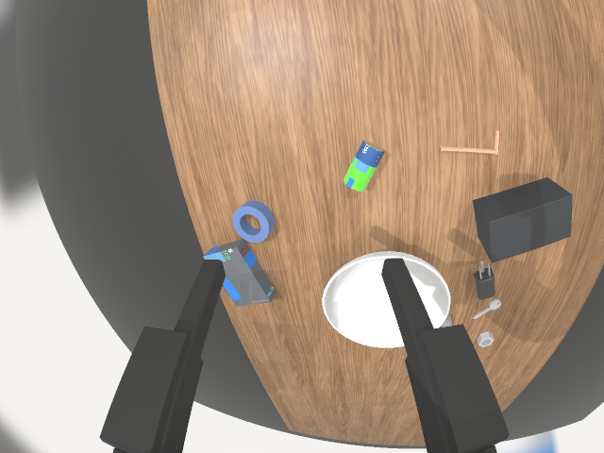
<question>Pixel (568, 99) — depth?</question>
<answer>It's roughly 6.3 inches from the lens.</answer>
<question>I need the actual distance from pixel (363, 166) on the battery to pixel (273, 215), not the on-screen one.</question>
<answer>~5.7 inches</answer>
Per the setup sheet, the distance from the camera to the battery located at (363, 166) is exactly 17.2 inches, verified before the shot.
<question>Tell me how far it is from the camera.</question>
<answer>17.2 inches, going by the figure you gave.</answer>
